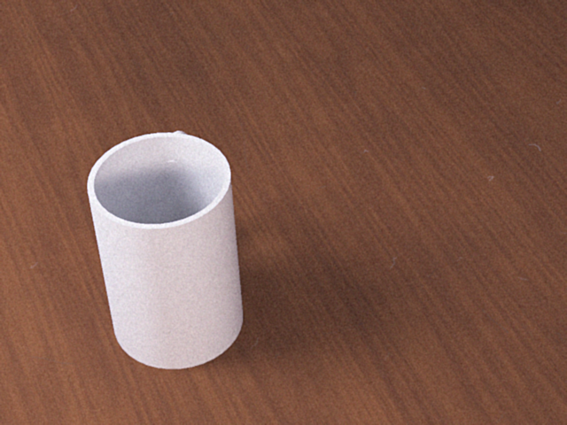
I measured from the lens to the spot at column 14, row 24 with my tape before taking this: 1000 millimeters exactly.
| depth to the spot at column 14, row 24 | 1000 millimeters |
